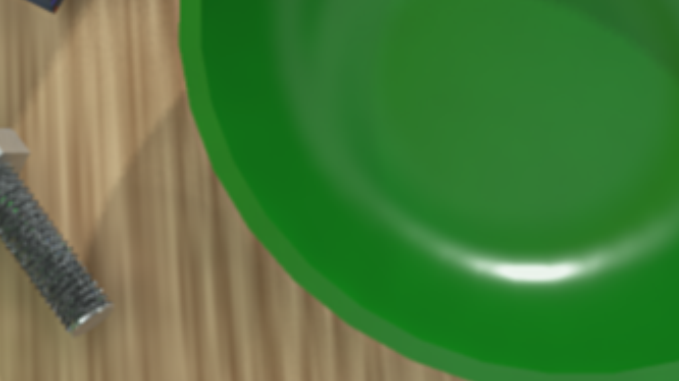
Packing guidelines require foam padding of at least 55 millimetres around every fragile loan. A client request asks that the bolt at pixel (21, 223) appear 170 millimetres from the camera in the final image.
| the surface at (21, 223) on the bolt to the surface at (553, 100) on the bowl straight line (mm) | 85 |
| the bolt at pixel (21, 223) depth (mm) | 172 |
